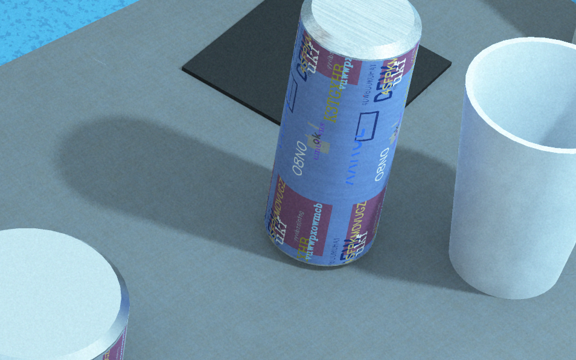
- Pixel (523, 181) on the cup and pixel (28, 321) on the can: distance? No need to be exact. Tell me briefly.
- Roughly 22 centimeters.
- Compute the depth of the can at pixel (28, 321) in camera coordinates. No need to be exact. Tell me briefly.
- The depth is 98 centimeters.
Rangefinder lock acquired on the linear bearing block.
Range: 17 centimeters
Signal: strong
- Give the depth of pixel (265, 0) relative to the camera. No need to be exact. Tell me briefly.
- 121 centimeters from the camera.
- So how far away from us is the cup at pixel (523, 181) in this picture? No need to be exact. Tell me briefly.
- Its depth is about 101 centimeters.
